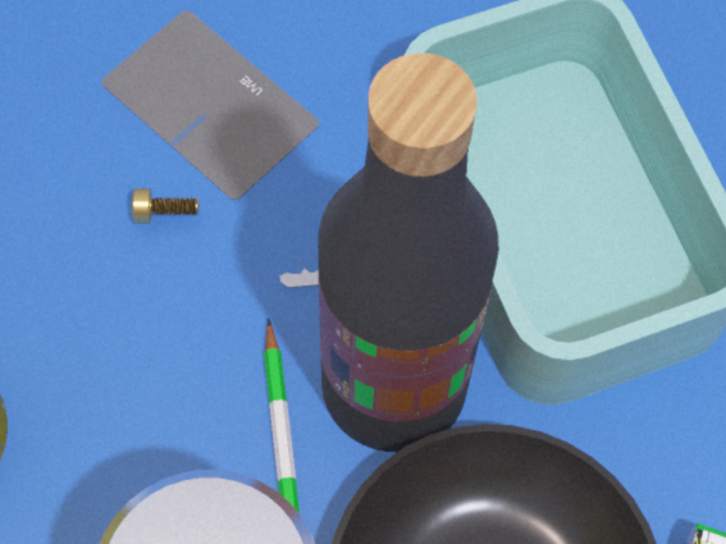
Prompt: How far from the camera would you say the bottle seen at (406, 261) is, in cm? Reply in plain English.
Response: The z-distance from the camera to the bottle seen at (406, 261) is 48.2 centimetres.

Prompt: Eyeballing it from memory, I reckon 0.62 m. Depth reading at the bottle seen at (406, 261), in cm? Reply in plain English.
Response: The bottle seen at (406, 261) is at a depth of 48.2 centimetres.

